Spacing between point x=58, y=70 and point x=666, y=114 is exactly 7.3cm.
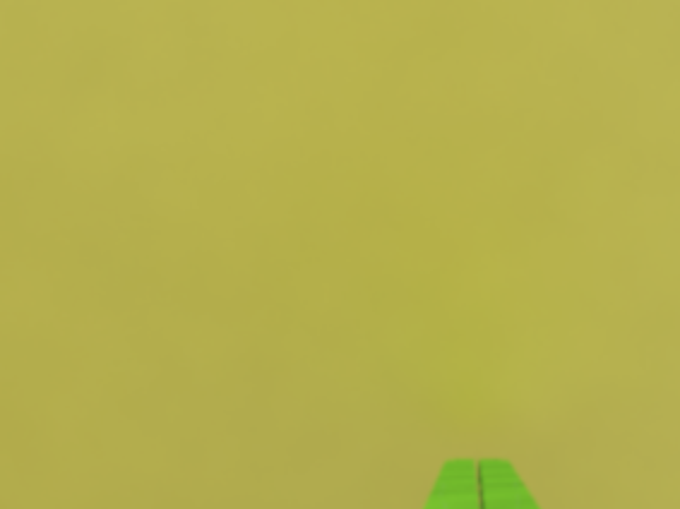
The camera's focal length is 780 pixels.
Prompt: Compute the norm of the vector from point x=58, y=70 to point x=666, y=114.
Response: 7.3cm.

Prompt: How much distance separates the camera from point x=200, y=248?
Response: Around 10.4cm.

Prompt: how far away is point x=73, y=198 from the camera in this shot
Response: Around 10.3cm.

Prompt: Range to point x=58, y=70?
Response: Around 9.5cm.

